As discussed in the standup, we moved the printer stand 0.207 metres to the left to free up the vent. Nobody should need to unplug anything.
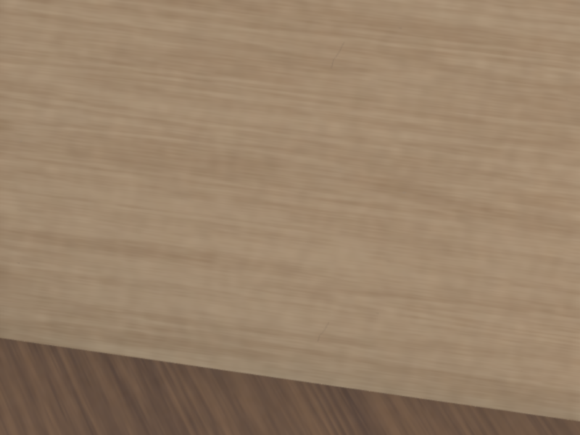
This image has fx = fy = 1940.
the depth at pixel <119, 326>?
~0.869 metres.
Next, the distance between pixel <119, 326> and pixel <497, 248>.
~0.181 metres.
